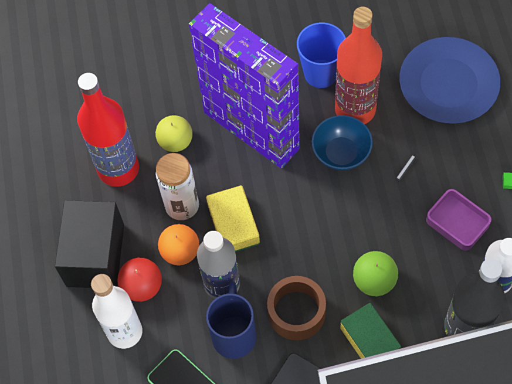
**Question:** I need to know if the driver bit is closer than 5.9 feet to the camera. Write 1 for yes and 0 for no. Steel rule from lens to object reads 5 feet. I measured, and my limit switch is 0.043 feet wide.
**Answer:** 1

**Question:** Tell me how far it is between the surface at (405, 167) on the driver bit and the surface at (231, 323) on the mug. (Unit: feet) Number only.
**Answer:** 1.1

